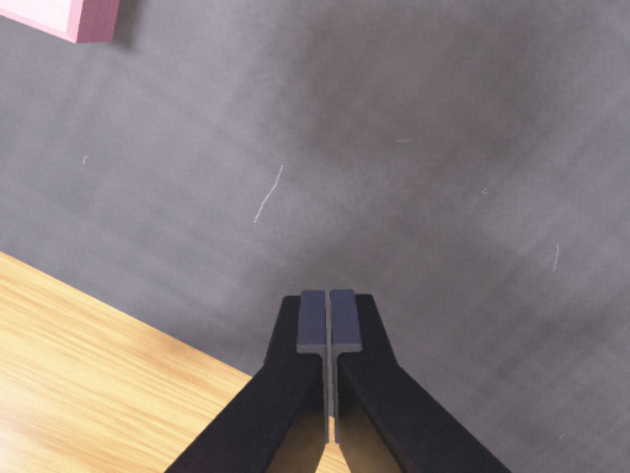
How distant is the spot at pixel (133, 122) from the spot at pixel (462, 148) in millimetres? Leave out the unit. 79
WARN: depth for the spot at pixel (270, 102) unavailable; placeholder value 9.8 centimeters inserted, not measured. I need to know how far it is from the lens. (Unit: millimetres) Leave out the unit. 107
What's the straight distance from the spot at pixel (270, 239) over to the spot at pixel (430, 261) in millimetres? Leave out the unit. 44
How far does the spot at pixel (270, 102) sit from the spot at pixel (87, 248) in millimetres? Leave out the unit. 61
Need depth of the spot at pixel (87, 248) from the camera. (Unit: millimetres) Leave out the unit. 120
